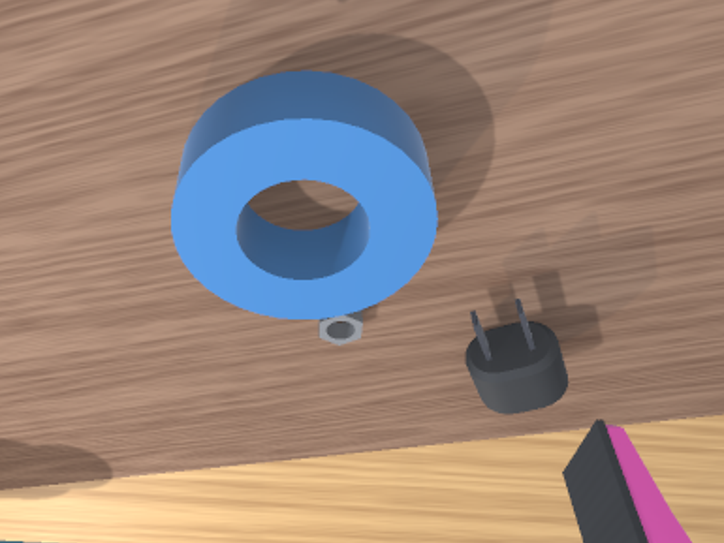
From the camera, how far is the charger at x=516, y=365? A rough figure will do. The charger at x=516, y=365 is at a depth of 0.21 m.
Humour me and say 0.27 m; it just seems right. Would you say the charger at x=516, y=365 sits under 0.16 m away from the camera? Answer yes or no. No
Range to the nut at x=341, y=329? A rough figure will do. The camera depth at the nut at x=341, y=329 is 0.22 m.
